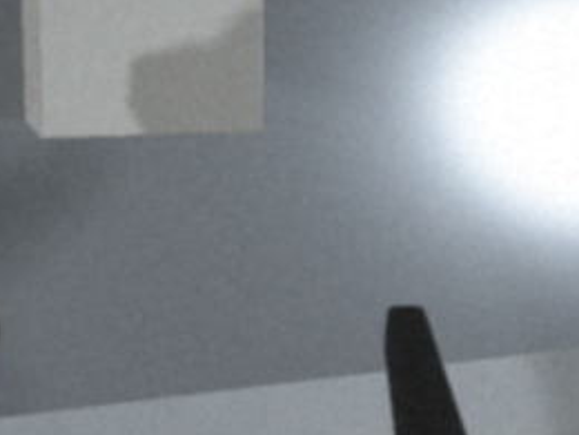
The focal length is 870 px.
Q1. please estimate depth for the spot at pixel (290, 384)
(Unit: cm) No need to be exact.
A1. 33 centimeters

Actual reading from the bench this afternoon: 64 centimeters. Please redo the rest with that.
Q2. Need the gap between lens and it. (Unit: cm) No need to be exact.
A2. 64 centimeters

